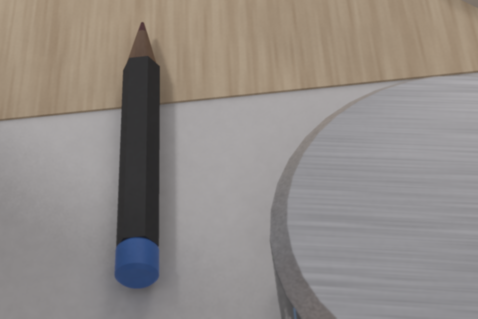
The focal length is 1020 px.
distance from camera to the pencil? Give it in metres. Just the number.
0.262
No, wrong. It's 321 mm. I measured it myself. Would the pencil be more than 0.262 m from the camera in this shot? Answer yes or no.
yes
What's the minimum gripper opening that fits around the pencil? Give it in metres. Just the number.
0.013
